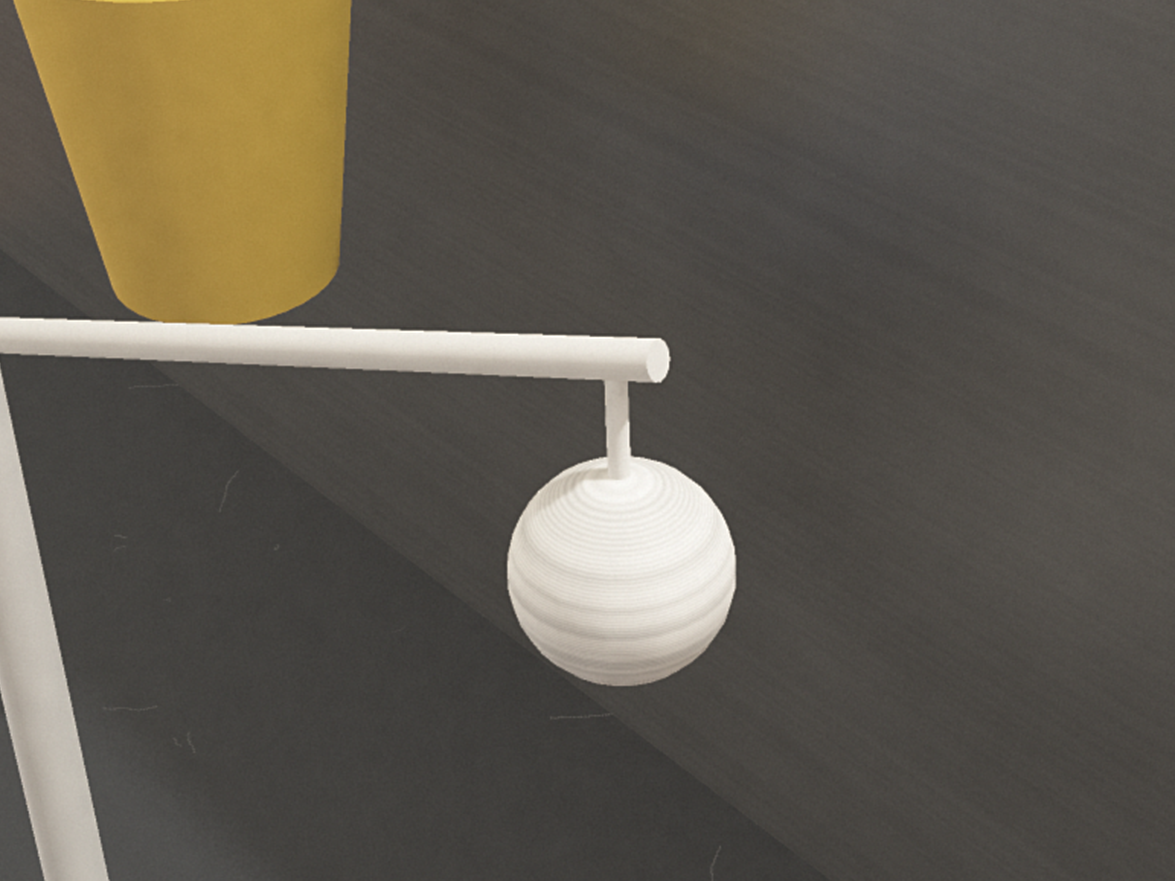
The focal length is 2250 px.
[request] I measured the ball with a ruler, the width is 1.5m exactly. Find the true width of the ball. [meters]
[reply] I think there's been a mix-up: it looks like 0.039m, not 1.5m.
